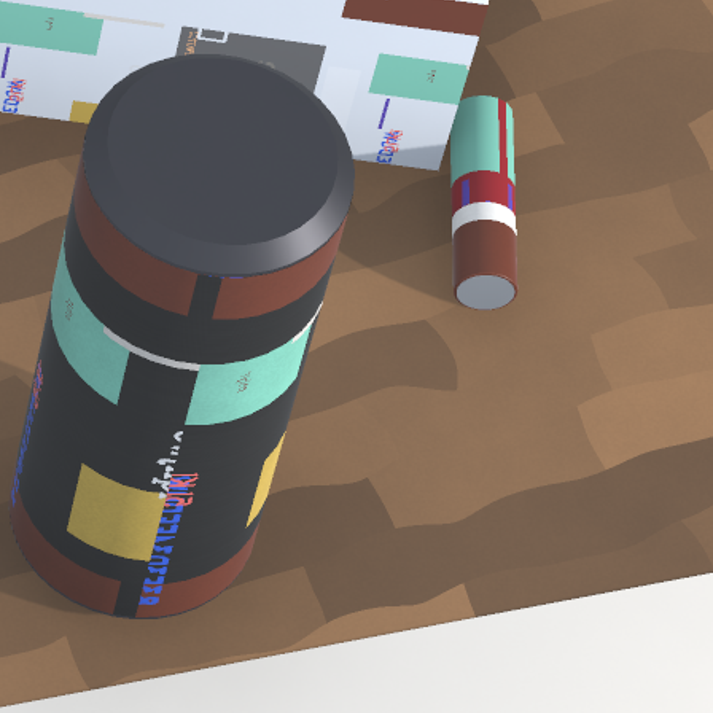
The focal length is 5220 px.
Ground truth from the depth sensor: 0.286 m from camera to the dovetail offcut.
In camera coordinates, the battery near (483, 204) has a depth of 1.161 m.
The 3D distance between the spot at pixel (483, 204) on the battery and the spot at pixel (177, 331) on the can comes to 0.166 m.
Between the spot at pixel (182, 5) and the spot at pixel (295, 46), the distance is 0.028 m.
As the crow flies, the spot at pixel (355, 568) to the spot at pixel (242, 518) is 0.046 m.
